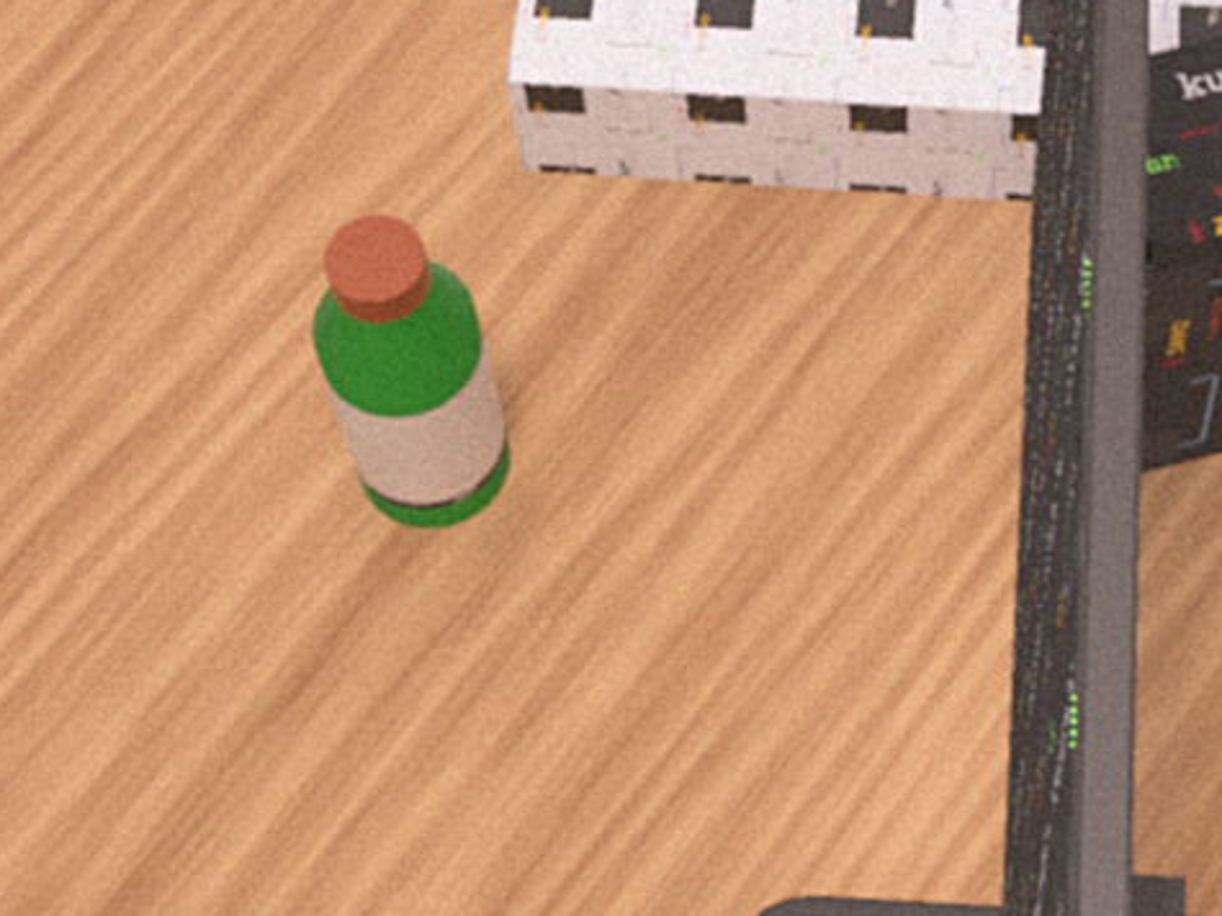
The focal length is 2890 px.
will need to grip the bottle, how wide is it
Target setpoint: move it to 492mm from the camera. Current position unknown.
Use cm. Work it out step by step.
Distance ≈ 88.6 cm
Edges: (332, 396), (484, 345)
Span in the image = sqrt((484 - 332)^2 + (396 - 345)^2) = 160 px
Physical span = distance * span in the image / focal length = 88.6 * 160 / 2890 = 4.9 cm
